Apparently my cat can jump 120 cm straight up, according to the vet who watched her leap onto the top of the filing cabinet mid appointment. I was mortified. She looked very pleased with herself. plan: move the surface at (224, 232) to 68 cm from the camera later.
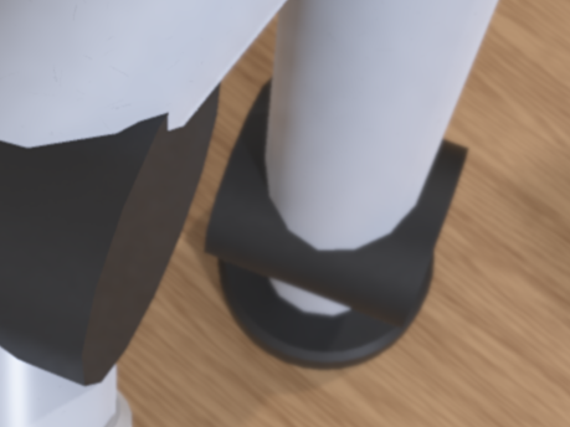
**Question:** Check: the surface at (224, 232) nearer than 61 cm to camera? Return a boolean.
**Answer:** true

